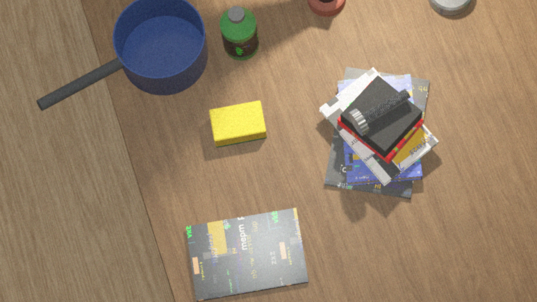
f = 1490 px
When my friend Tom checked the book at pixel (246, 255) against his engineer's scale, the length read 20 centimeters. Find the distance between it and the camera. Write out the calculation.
Physical size = 20.0 cm (given)
Edge pixels: (191, 264), (302, 245)
Size in pixels = sqrt((302 - 191)^2 + (264 - 245)^2) = 113 px
Distance from the camera = focal length * physical size / size in pixels = 1490 * 20.0 / 113 = 263.7 cm
